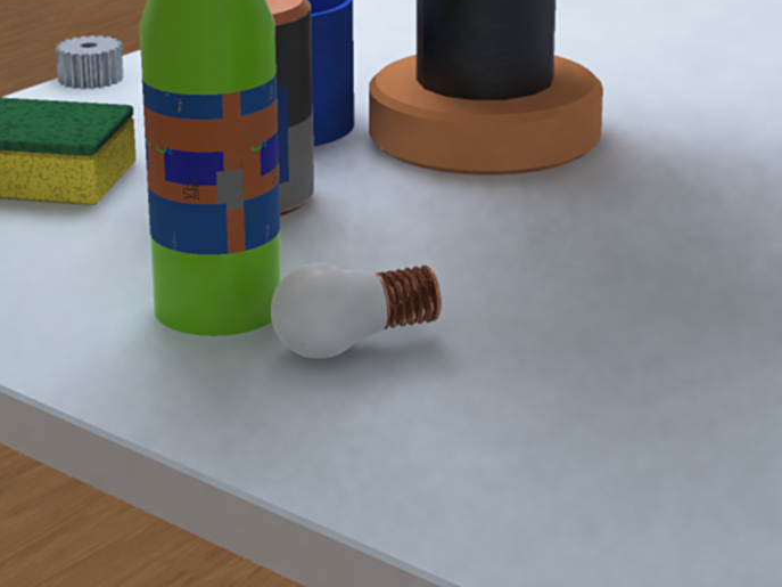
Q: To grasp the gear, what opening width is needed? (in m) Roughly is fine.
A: Approximately 0.04 m.
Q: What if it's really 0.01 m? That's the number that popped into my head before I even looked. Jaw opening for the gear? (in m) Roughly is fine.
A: Approximately 0.04 m.
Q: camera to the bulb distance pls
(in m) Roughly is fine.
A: Approximately 0.79 m.
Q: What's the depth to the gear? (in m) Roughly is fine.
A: Approximately 1.18 m.
